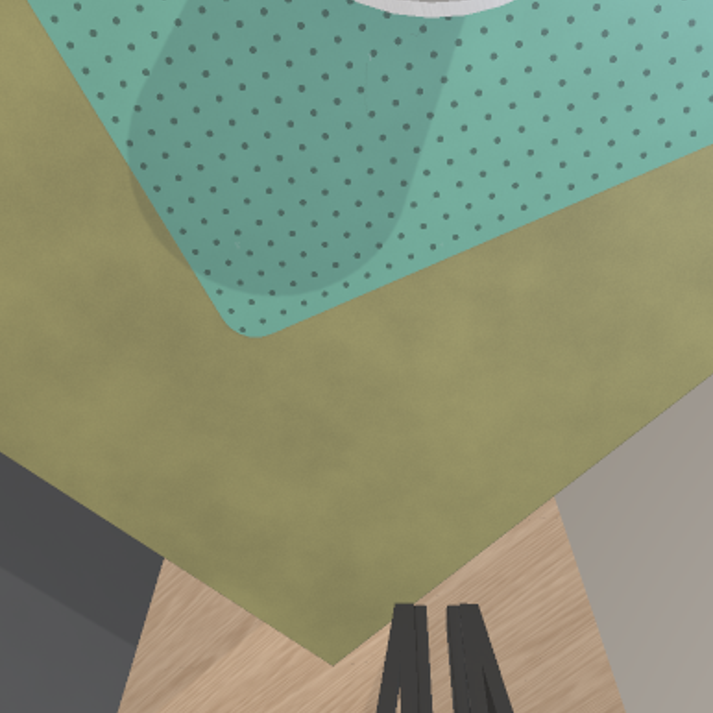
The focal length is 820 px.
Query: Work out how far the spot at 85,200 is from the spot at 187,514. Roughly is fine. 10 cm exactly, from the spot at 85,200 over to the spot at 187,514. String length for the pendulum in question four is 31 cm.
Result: 10 cm
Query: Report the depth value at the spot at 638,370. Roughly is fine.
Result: 23 cm
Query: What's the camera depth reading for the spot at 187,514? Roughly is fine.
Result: 25 cm
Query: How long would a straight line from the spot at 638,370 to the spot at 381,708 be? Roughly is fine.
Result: 16 cm
